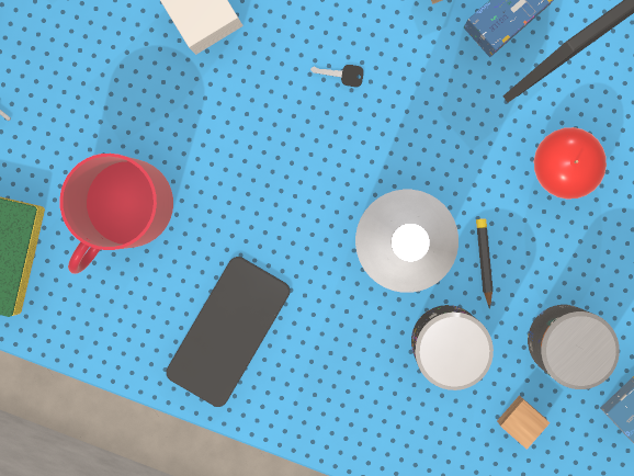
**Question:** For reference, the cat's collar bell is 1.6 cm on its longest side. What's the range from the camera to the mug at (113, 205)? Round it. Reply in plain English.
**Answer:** The depth is 135 cm.

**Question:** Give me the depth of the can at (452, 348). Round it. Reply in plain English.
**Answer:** The can at (452, 348) sits about 123 cm away.

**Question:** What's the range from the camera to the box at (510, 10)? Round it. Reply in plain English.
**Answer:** Somewhere near 128 cm.

